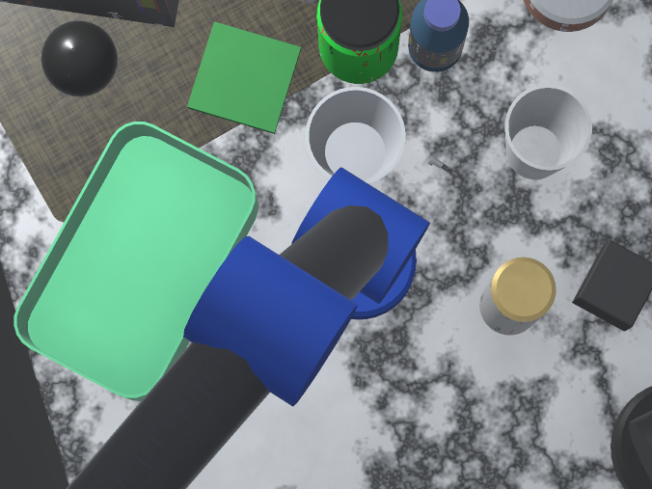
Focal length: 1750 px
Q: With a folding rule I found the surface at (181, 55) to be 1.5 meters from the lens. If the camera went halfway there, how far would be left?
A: 0.75 meters.
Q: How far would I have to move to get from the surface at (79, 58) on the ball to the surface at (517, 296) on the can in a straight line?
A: 0.41 meters.
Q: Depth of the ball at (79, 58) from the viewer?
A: 1.44 meters.
